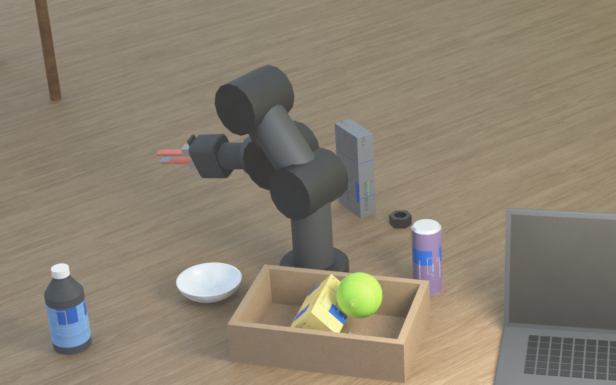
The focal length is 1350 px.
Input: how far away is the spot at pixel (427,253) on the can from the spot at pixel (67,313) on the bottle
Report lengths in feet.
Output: The direct distance between the spot at pixel (67,313) on the bottle and the spot at pixel (427,253) on the can works out to 2.1 ft.
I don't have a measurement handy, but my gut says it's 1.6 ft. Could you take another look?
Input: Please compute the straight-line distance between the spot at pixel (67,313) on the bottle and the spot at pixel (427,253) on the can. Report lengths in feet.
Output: A string stretched from the spot at pixel (67,313) on the bottle to the spot at pixel (427,253) on the can would measure 2.1 ft.
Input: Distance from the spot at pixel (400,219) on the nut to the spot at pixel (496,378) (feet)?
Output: As the crow flies, the spot at pixel (400,219) on the nut to the spot at pixel (496,378) is 1.8 ft.
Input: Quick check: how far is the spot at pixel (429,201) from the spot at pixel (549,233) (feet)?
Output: The straight-line distance between the spot at pixel (429,201) and the spot at pixel (549,233) is 1.8 ft.
